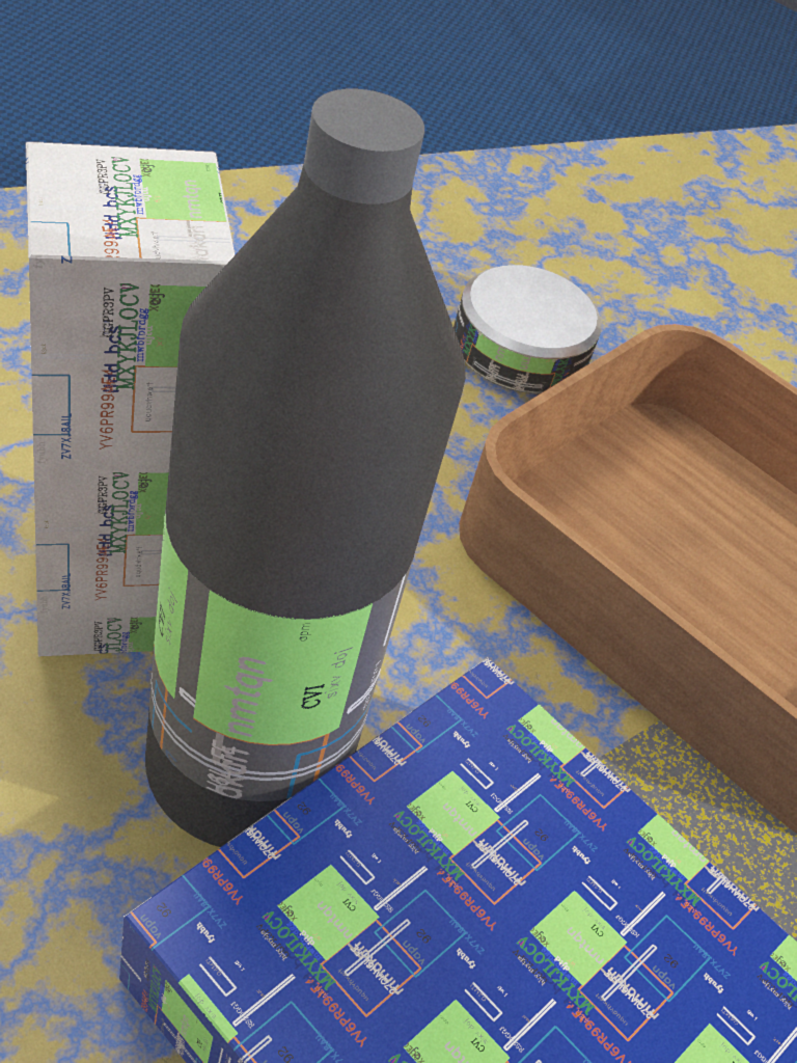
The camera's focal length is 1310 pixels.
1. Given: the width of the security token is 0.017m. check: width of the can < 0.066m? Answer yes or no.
No
